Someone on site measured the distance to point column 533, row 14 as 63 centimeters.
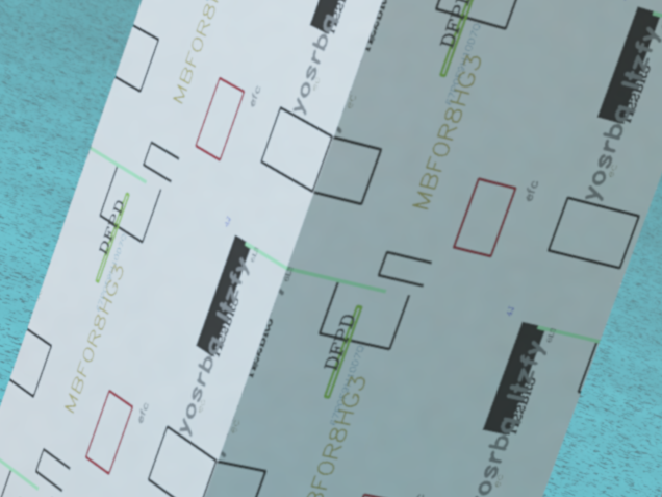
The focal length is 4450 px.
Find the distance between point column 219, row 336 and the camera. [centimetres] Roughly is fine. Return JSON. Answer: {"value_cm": 63}
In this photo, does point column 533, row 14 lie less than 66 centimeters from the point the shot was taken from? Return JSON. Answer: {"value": true}
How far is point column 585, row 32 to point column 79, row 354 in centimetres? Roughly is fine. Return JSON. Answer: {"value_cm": 9}
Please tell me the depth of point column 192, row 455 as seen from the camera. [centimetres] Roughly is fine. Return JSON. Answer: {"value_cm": 63}
